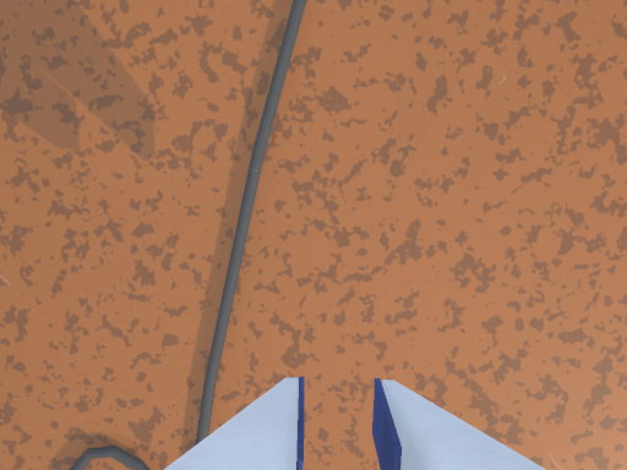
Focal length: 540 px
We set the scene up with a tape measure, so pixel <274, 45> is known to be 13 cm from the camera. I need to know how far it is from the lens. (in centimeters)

13 cm.

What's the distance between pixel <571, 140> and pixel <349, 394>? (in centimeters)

8 cm

